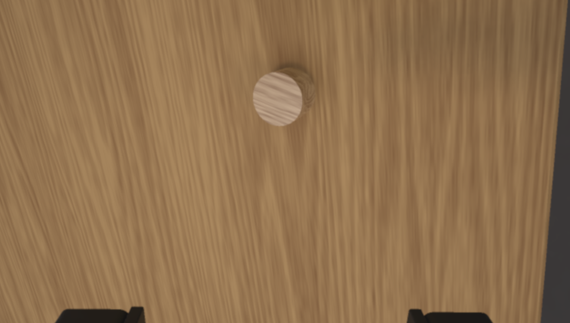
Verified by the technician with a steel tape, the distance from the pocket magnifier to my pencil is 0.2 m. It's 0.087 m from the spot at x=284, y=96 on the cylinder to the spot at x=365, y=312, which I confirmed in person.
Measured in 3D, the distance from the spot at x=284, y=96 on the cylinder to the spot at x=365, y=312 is 0.087 m.
